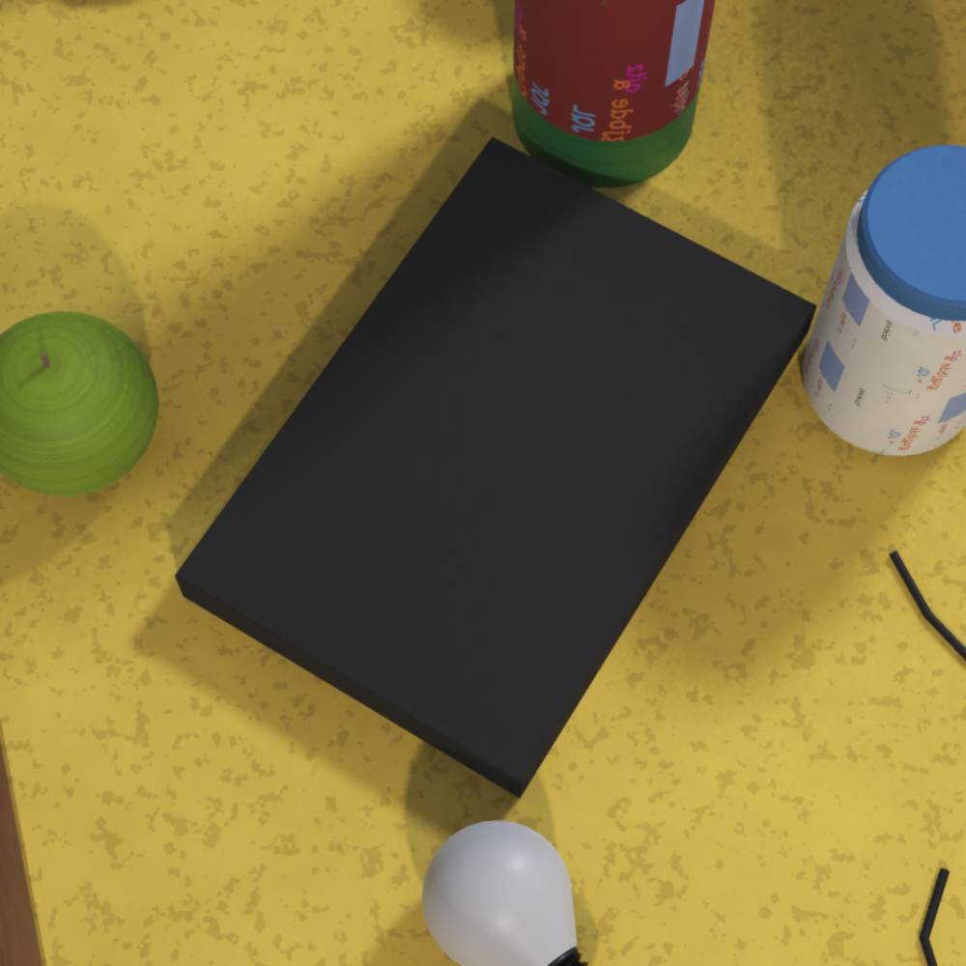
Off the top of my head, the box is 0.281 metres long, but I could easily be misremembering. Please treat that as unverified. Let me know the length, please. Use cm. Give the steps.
Depth ≈ 85.1 cm
Opposite edges: (344, 692), (639, 214)
Span in pixels = √((639 − 344)² + (692 − 214)²) = 562 px
Focal length ≈ 1950 px
Real span = depth × span in pixels ÷ focal length = 85.1 × 562 ÷ 1950 = 24.5 cm
